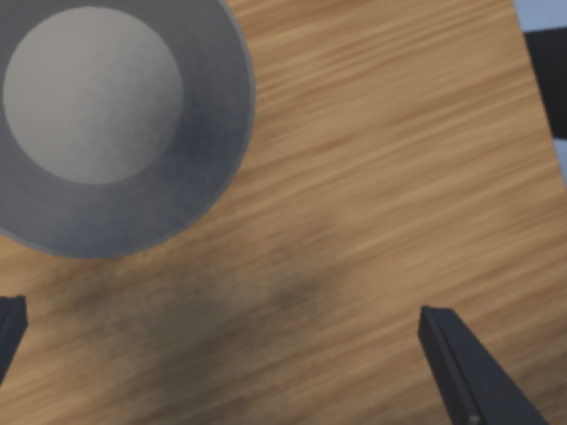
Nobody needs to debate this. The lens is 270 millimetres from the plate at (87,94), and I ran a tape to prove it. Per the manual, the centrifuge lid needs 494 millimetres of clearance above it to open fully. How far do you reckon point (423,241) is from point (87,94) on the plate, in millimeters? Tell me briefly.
It comes to 160 millimetres.
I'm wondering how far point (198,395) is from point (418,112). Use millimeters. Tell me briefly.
Straight line: 155 millimetres.
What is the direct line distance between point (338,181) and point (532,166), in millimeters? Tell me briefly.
I get 92 millimetres.
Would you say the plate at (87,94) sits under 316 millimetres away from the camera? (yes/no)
yes
